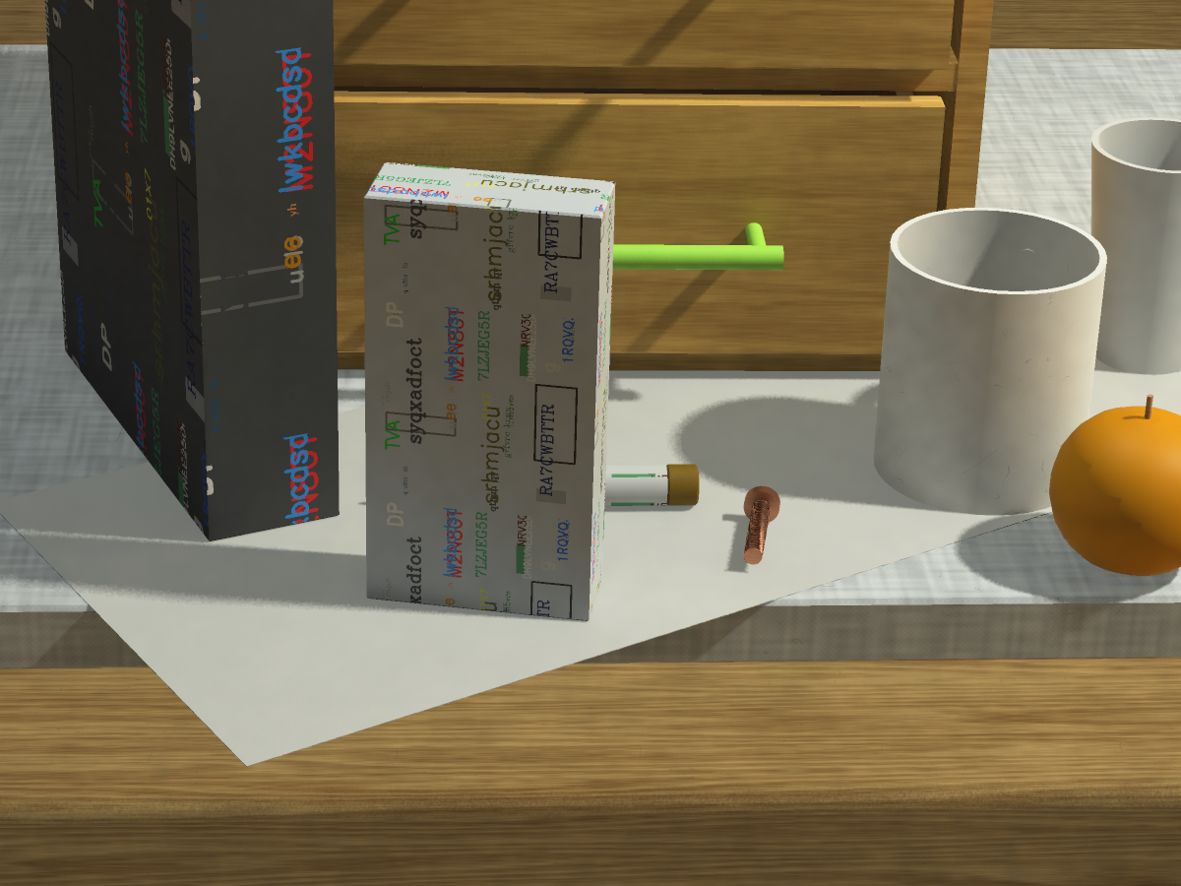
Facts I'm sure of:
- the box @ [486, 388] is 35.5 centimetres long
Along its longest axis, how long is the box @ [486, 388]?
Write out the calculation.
True size ≈ 35.5 cm (as stated)
Answer: 35.5 cm
